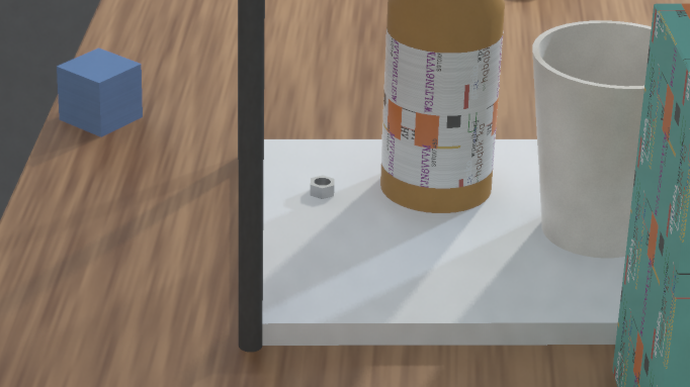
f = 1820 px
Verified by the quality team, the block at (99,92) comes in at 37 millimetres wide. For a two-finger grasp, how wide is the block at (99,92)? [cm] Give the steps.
True size = 3.7 cm, as given
Answer: 3.7 cm
